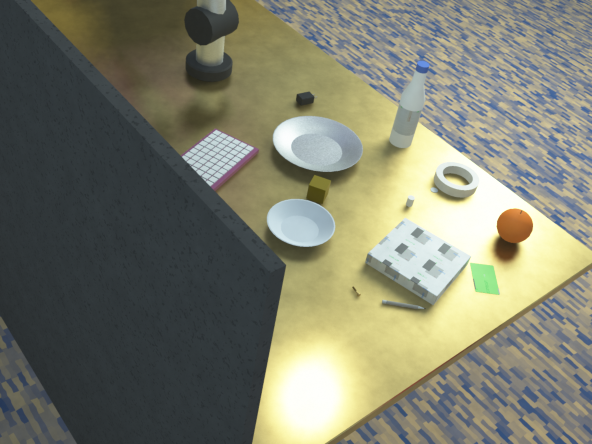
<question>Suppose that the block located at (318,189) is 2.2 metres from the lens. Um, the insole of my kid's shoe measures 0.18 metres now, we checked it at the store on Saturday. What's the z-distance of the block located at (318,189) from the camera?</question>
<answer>2.2 metres.</answer>
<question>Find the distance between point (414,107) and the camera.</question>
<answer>Approx. 2.398 metres.</answer>
